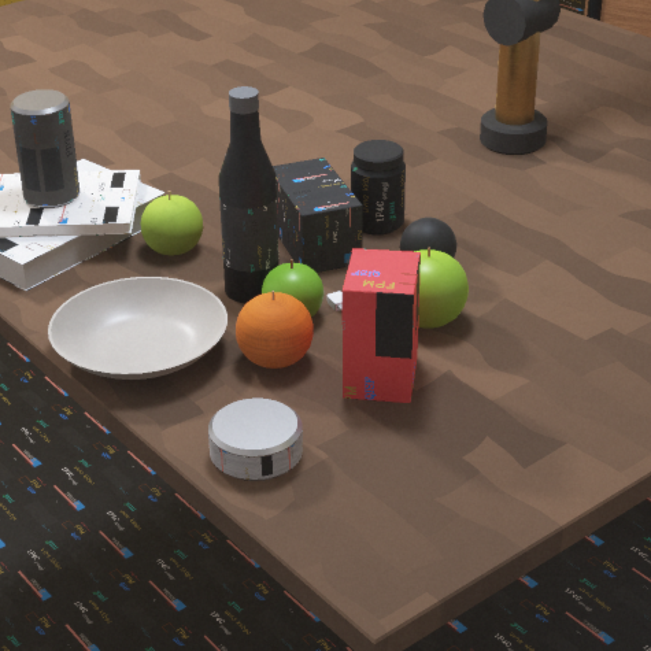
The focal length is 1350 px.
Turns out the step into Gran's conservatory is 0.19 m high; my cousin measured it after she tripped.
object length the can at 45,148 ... 0.13 m
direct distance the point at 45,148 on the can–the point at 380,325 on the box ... 0.48 m
